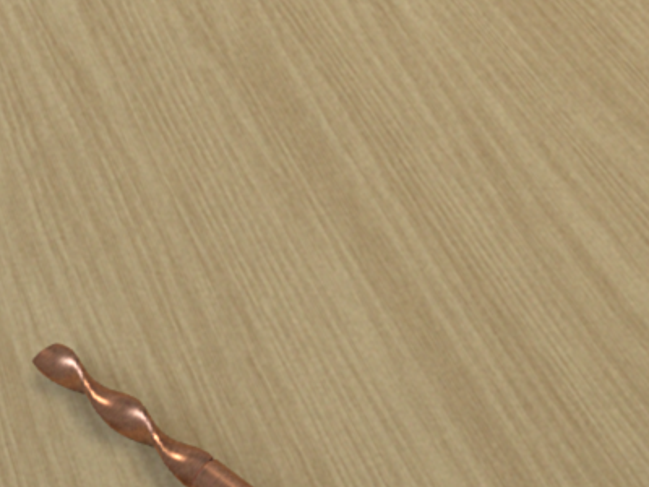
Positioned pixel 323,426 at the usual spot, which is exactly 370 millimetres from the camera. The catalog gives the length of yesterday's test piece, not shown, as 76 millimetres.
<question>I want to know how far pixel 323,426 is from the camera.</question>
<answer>370 millimetres.</answer>
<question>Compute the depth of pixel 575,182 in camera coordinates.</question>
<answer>~434 millimetres.</answer>
